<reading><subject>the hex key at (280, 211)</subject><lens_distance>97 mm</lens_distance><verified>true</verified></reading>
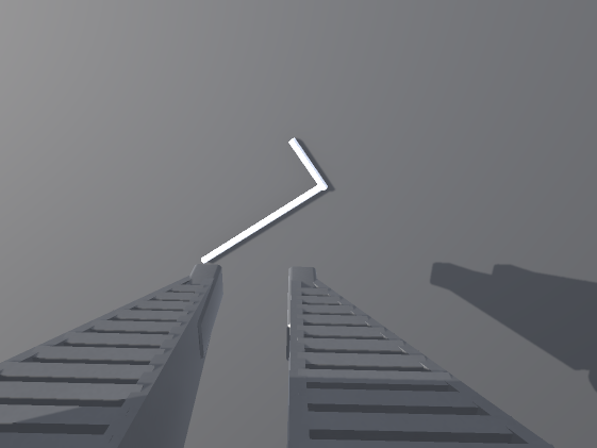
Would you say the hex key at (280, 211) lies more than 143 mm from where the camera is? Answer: nope
